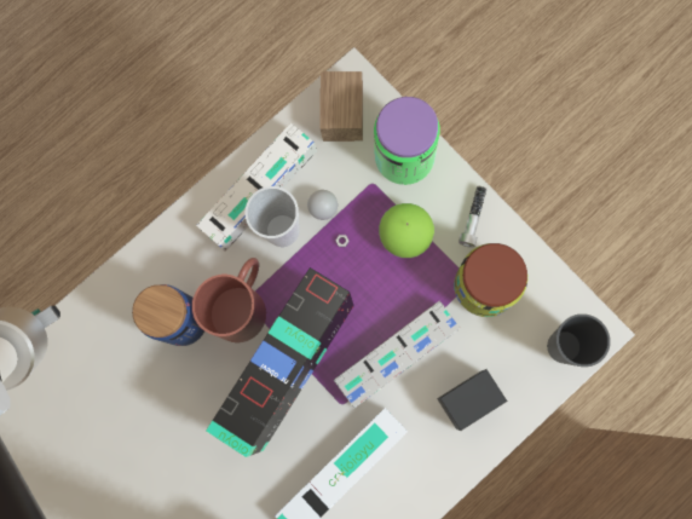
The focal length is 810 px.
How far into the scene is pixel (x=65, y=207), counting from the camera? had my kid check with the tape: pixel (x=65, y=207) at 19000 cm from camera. 19000 cm can't be right. It looks like about 212.6 cm.
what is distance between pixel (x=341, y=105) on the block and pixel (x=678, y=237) 124.6 cm
